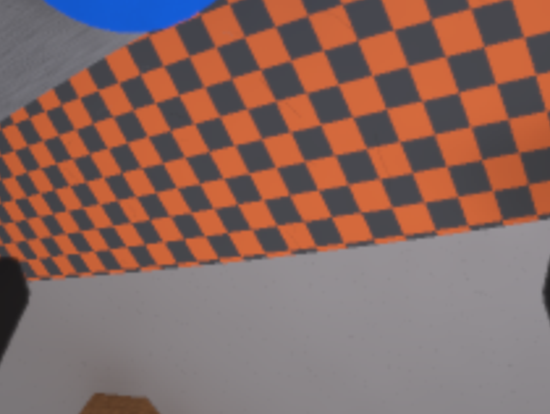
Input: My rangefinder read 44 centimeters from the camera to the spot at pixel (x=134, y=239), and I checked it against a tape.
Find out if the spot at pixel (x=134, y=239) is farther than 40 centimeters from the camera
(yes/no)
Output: yes
